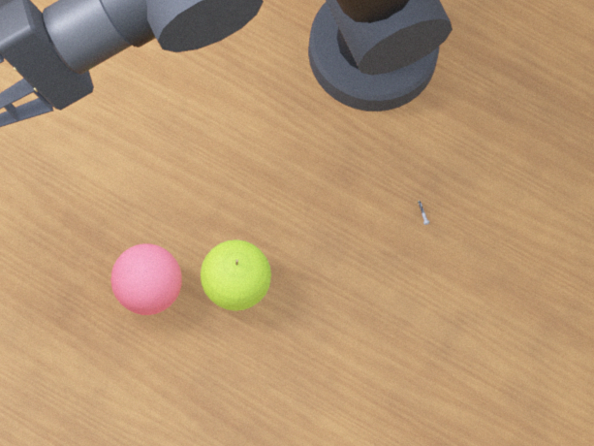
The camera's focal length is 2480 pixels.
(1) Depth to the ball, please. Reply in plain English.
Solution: The ball sits 2.3 m from the camera.
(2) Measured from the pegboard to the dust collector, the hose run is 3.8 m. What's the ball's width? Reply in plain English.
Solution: Measured across, the ball comes to 0.06 m.
